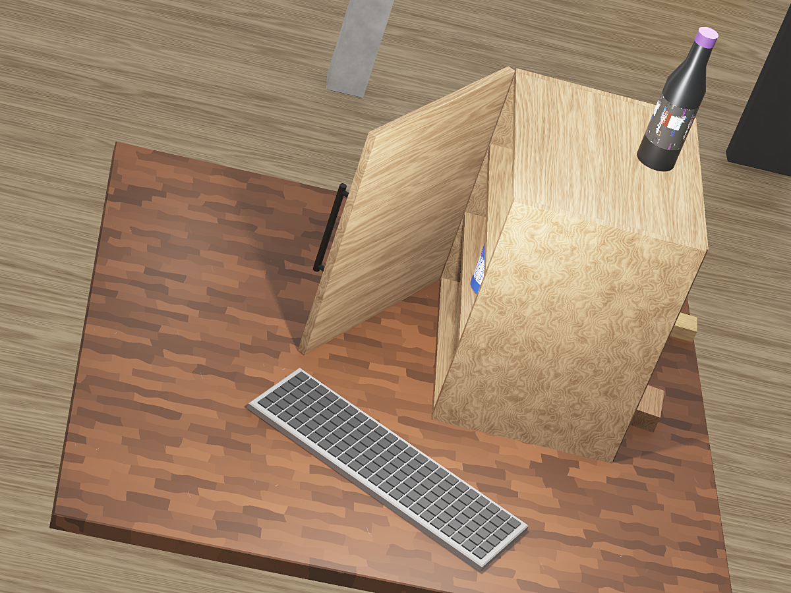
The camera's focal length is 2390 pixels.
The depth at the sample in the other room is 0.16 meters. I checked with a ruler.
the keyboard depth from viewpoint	3.5 meters
